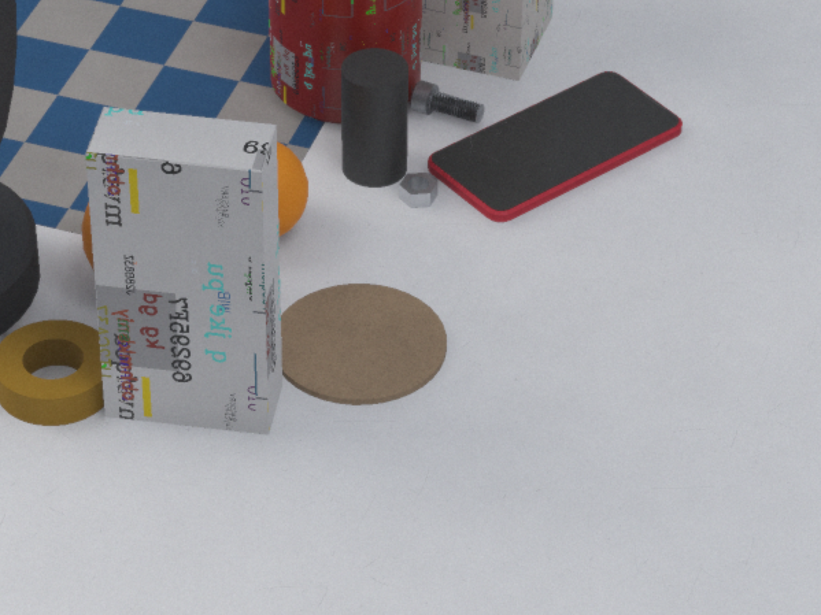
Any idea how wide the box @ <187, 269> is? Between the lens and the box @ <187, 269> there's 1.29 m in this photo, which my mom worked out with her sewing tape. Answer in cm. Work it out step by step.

Distance ≈ 129.0 cm (your figure)
Edge pixels: (95, 272), (278, 268)
Size in pixels = √((278 - 95)² + (272 - 268)²) = 183 px
Focal length ≈ 3050 px
Physical size = distance × size in pixels / focal length = 129.0 × 183 / 3050 = 7.7 cm
